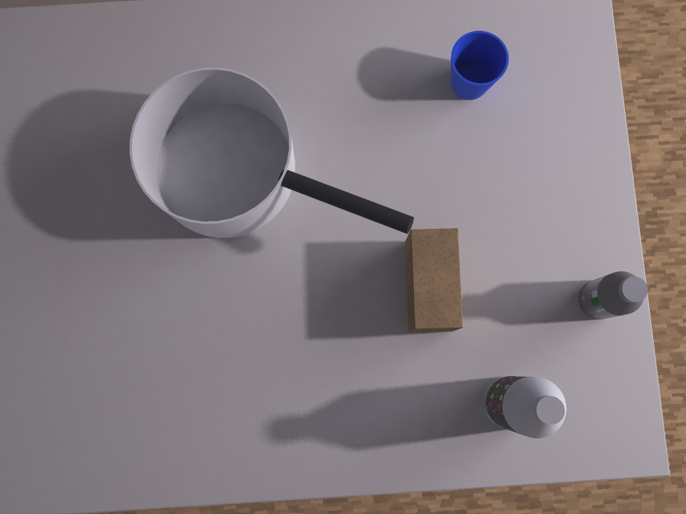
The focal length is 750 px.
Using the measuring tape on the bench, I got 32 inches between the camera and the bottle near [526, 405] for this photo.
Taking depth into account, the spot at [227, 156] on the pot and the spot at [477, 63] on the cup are 14.4 inches apart.
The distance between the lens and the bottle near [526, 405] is 32 inches.
